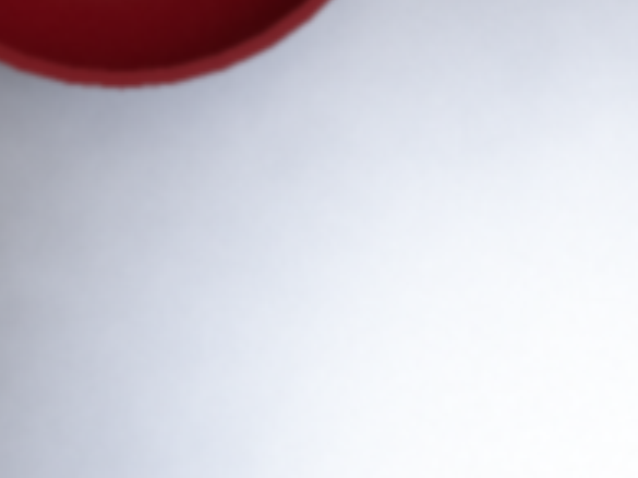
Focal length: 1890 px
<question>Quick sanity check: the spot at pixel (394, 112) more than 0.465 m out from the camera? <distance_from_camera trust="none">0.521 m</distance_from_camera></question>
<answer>No</answer>
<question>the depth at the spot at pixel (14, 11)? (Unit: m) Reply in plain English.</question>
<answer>Its depth is about 0.352 m.</answer>
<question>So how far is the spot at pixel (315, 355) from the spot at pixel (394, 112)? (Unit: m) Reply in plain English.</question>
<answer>About 0.05 m.</answer>
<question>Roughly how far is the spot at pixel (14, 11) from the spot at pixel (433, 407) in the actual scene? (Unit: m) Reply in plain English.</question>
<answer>About 0.111 m apart.</answer>
